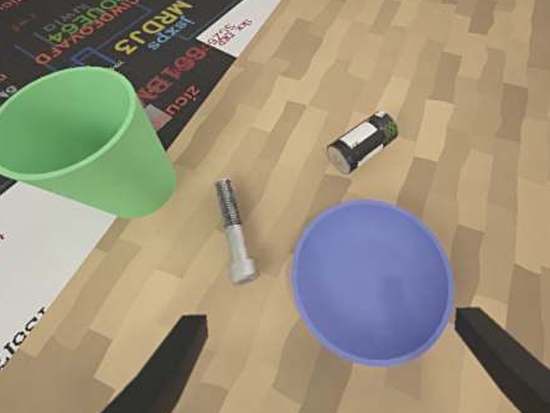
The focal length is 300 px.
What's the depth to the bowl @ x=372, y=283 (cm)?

Approximately 18.4cm

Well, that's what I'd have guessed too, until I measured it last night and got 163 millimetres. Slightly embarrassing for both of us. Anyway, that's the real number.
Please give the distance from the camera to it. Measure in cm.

16.3cm

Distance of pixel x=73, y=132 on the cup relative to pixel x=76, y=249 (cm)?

Approximately 7.2cm

